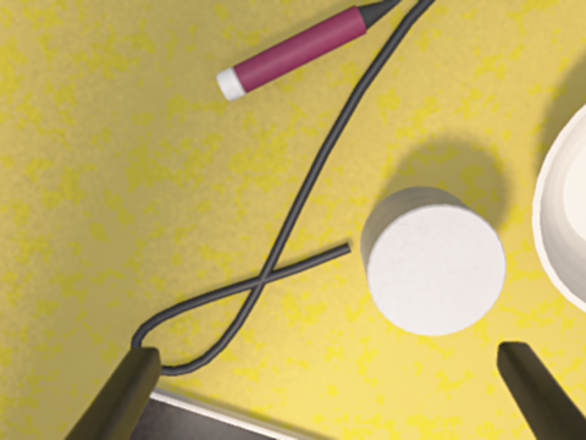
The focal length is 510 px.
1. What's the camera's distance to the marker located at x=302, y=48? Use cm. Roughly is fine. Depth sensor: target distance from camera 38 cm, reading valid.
38 cm
